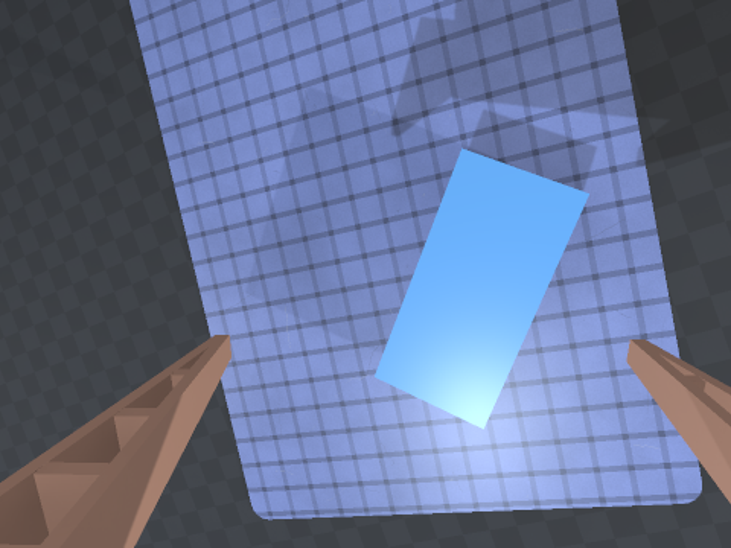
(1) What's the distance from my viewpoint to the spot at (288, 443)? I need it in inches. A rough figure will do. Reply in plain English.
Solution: Approximately 12 inches.
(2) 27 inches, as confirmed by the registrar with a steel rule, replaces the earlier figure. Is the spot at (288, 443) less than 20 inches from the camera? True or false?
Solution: False.
